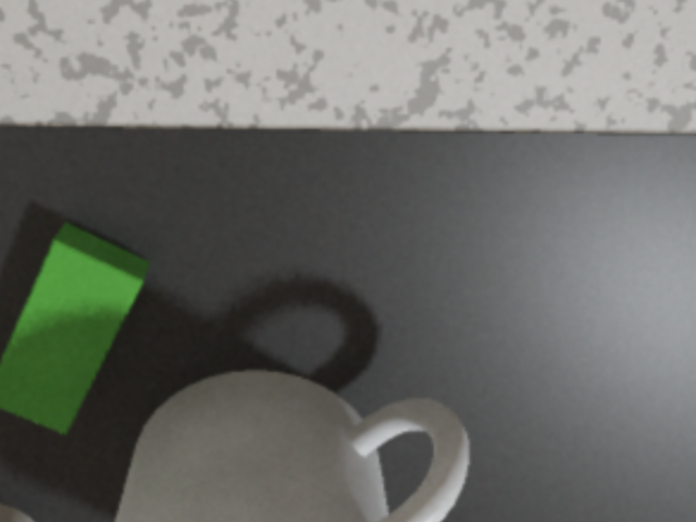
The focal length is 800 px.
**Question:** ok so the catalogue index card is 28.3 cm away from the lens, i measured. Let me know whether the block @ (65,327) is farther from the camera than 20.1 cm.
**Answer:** Yes.

